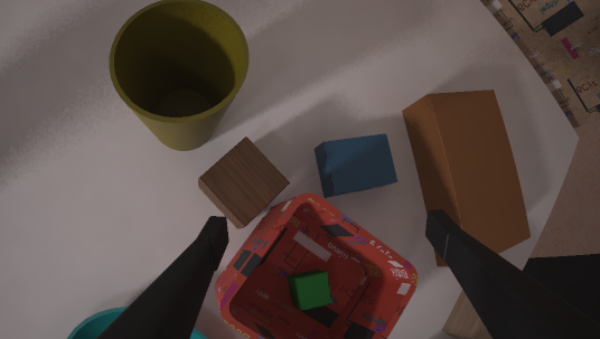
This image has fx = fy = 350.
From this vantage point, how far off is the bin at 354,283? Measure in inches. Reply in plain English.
In camera coordinates, the bin at 354,283 has a depth of 11.7in.
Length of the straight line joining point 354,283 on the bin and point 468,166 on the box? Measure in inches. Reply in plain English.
Measured point to point, point 354,283 on the bin and point 468,166 on the box are 5.8in apart.
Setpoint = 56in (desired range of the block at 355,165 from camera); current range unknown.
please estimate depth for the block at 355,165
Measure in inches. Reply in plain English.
The camera depth at the block at 355,165 is 11.6in.
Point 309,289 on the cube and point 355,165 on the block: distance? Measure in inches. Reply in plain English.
As the crow flies, point 309,289 on the cube to point 355,165 on the block is 4.3in.
